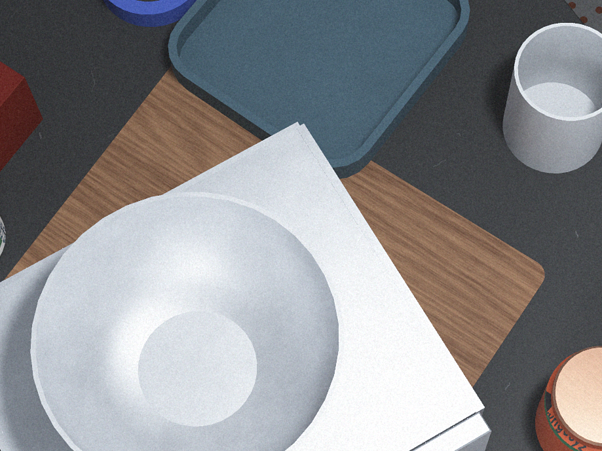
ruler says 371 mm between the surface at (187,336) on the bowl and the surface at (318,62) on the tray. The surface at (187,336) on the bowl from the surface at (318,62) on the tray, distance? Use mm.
371 mm
